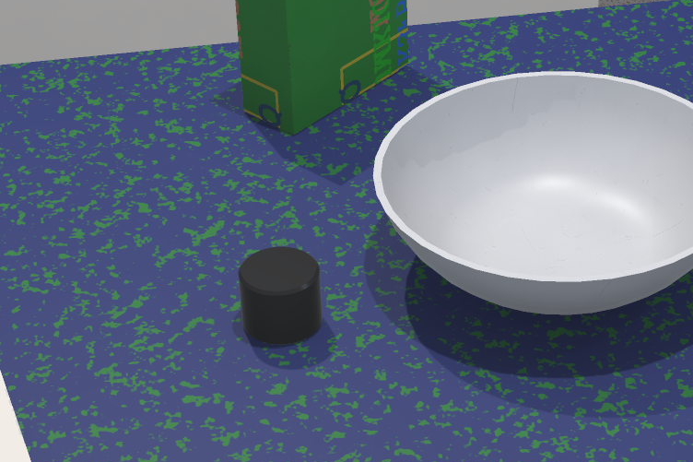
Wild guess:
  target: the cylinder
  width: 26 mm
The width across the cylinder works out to 29 mm.
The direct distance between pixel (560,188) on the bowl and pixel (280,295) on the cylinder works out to 143 mm.
